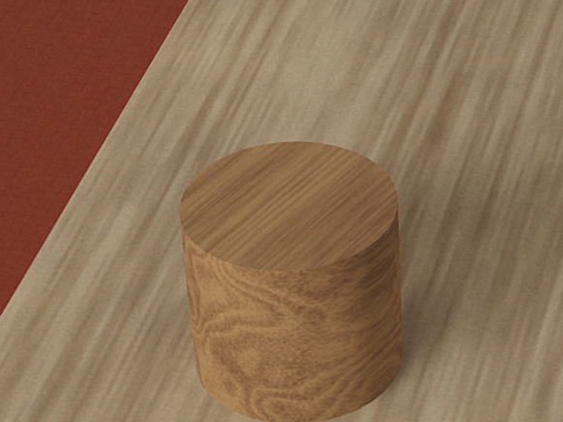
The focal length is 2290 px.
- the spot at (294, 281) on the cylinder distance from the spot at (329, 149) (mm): 47
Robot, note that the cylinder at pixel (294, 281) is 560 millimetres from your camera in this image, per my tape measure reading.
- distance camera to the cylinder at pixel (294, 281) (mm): 560
